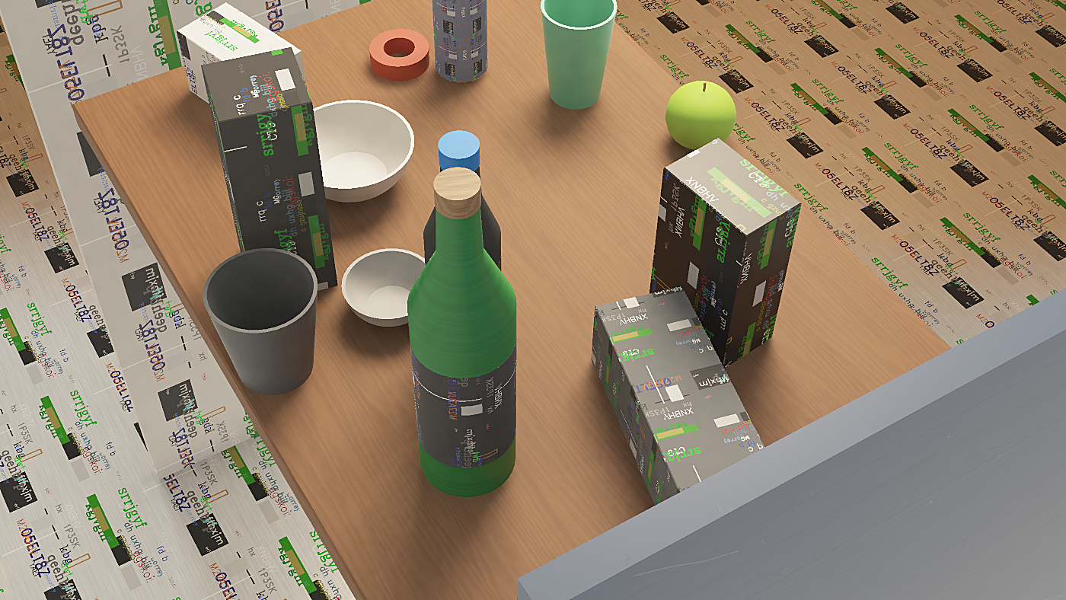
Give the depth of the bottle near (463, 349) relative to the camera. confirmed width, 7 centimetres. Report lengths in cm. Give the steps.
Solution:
Real span ≈ 7.0 cm, as given
Endpoints: (409, 332), (515, 332)
Span in pixels = 515 - 409 = 106 px
Focal length ≈ 1390 px
Distance from the camera = focal length * real span / span in pixels = 1390 * 7.0 / 106 = 91.8 cm
